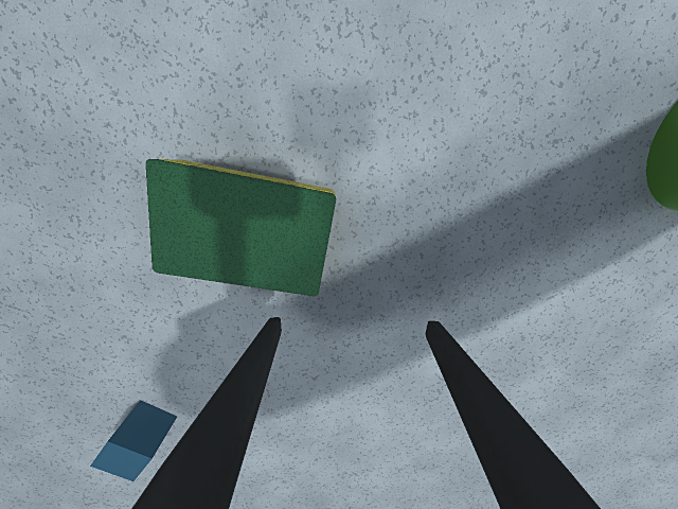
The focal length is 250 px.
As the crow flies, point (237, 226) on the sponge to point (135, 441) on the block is 196 mm.
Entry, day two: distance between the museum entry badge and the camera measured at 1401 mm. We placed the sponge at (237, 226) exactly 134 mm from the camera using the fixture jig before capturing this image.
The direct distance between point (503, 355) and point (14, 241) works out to 368 mm.
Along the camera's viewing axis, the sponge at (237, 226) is 134 mm out.
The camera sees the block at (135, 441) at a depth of 190 mm.
